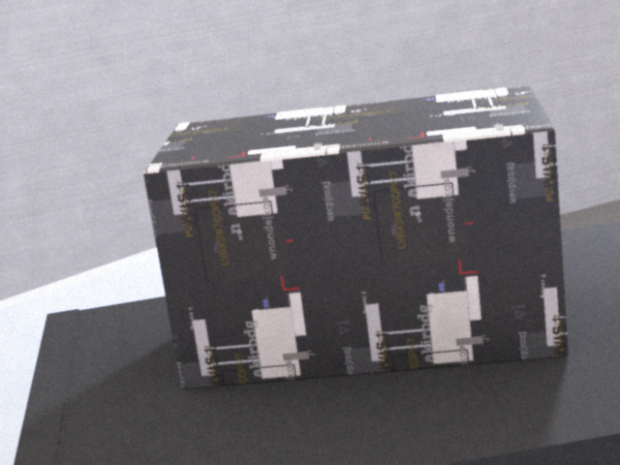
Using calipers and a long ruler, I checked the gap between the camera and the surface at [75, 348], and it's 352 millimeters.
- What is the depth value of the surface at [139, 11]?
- 2670 millimeters
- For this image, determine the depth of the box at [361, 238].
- 297 millimeters
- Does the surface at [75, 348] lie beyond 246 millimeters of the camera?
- yep
